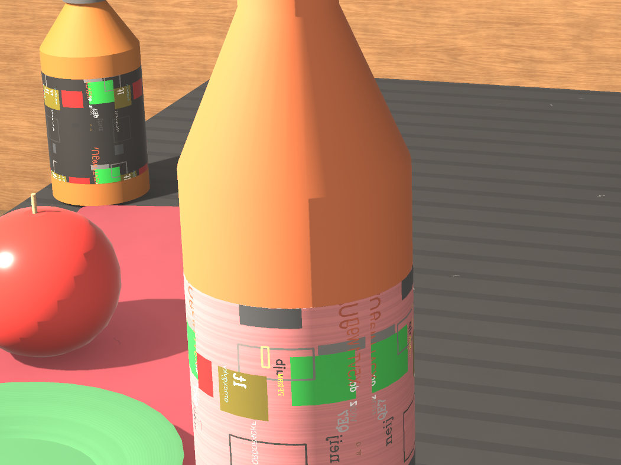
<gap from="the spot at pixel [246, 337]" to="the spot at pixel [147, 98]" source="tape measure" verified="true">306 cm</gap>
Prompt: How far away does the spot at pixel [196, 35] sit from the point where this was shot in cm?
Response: 342.8 cm

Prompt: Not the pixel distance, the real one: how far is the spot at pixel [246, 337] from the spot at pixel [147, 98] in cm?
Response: 306 cm

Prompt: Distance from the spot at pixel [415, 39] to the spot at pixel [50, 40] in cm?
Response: 233.1 cm

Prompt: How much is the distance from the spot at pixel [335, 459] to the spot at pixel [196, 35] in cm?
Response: 297.6 cm

